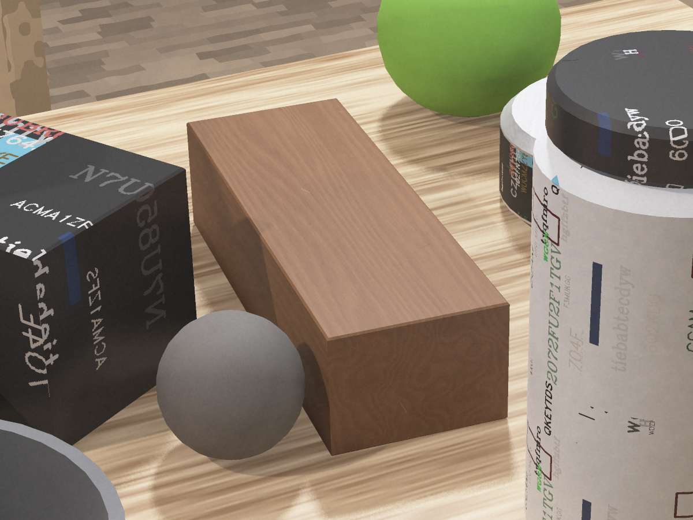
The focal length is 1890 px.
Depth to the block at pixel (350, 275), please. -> 22 in
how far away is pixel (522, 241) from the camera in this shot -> 25.9 in
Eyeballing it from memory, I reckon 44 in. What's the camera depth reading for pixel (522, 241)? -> 25.9 in
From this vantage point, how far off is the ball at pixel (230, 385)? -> 20.5 in
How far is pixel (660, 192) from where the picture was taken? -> 16.9 in
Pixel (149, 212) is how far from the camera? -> 21.8 in
